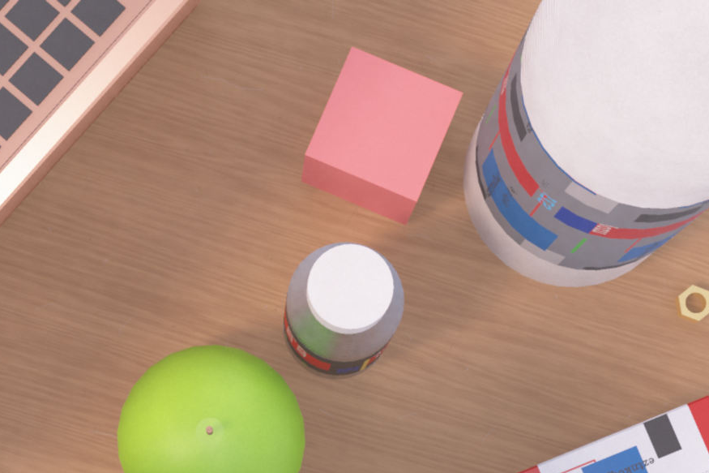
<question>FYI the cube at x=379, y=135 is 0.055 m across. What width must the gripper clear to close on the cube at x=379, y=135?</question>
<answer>0.055 m</answer>
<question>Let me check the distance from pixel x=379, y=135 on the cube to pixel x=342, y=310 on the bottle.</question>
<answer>about 0.113 m</answer>
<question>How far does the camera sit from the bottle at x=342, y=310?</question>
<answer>about 0.764 m</answer>
